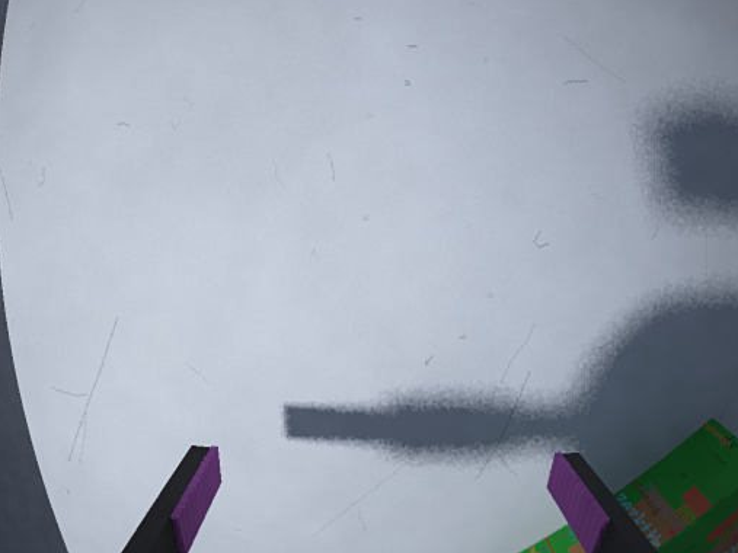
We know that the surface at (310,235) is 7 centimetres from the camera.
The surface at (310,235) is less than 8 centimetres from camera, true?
yes
